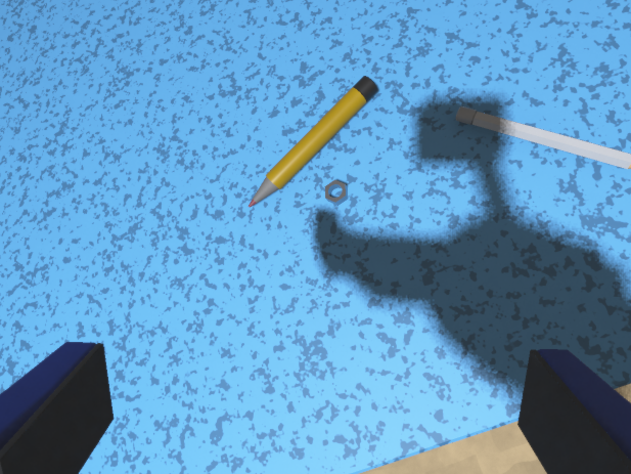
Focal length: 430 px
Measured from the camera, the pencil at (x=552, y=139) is 11in away.
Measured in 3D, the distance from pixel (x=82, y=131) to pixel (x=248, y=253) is 9in.
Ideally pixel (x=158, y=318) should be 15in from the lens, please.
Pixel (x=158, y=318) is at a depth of 14in.
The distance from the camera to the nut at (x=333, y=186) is 13in.
